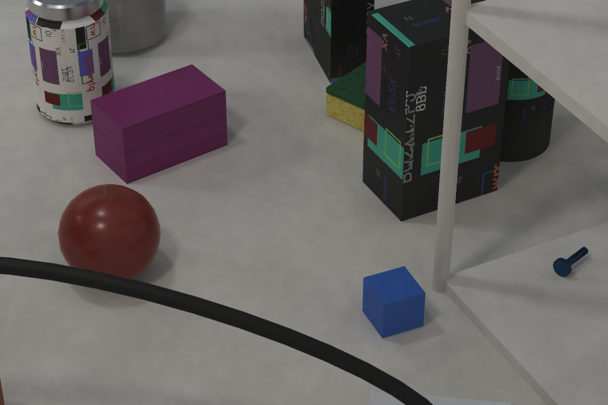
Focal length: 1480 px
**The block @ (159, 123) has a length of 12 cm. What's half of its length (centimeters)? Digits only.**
6

